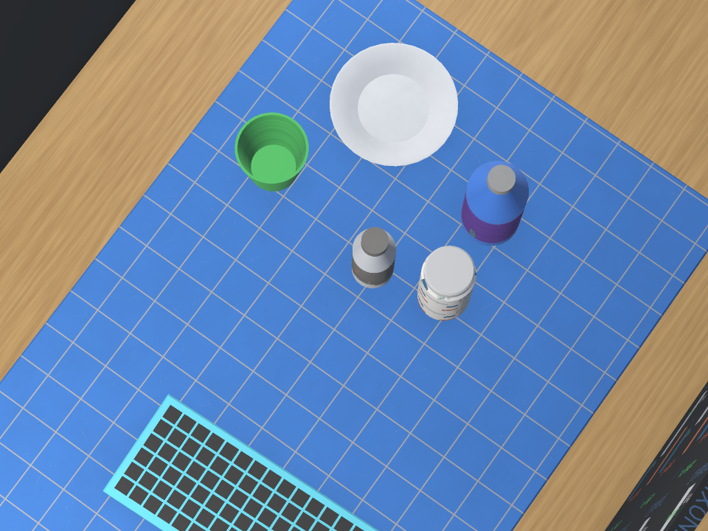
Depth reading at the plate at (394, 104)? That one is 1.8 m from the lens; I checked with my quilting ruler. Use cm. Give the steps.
Depth ≈ 180.0 cm (your figure)
No estimate is needed, so the answer is 180.0 cm.
